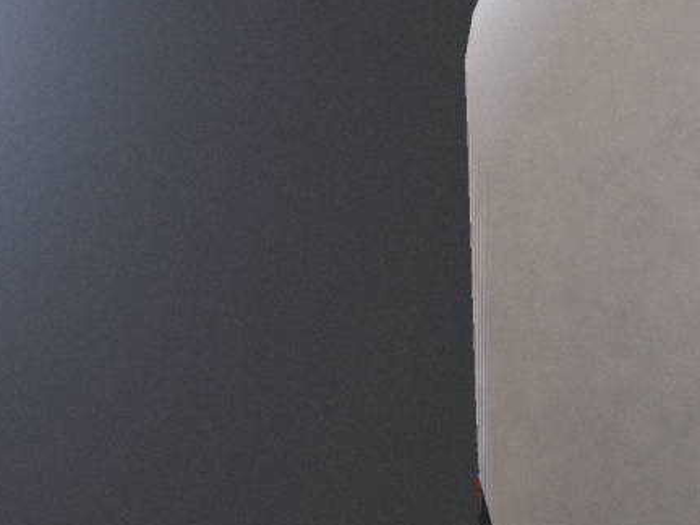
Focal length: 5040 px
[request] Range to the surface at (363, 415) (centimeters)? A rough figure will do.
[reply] 88 cm
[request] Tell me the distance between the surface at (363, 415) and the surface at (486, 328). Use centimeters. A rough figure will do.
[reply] 24 cm
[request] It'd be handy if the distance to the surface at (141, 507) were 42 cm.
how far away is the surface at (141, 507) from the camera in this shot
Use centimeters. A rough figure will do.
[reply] 87 cm
